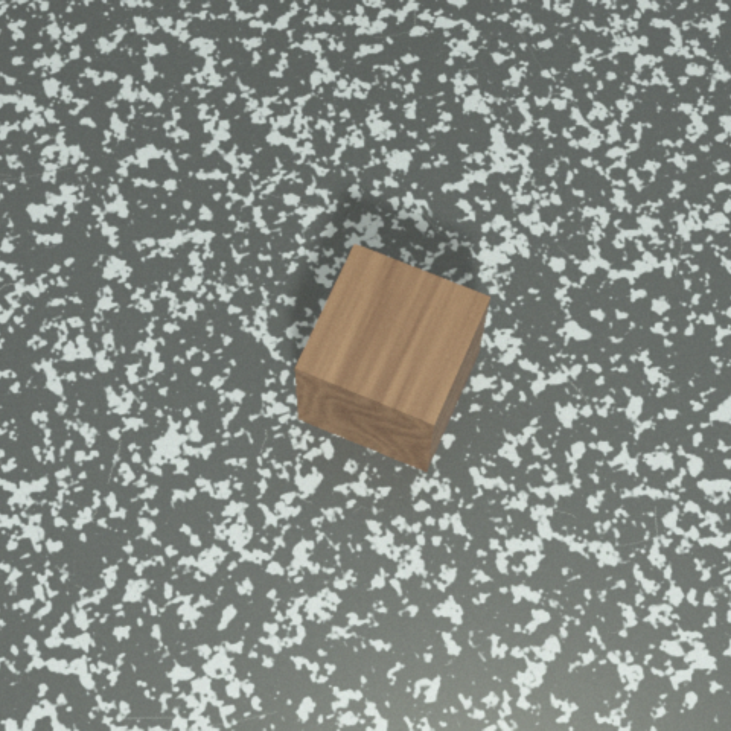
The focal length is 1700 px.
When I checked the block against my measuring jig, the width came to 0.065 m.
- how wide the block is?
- 0.065 m
